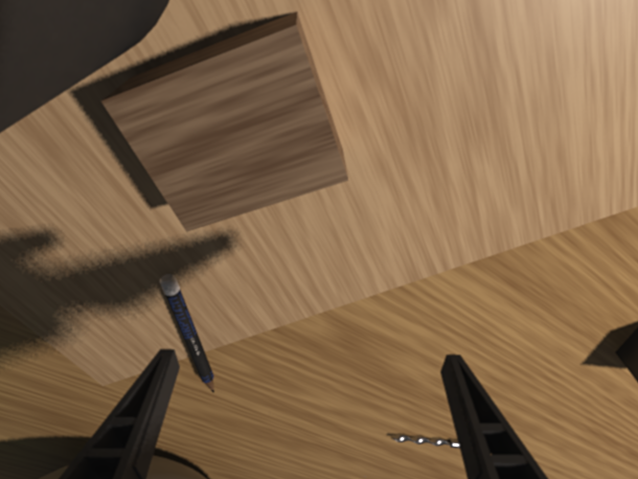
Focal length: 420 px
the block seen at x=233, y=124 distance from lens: 12.8 cm
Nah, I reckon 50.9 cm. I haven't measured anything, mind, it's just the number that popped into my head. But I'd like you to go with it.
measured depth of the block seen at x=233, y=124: 12.8 cm
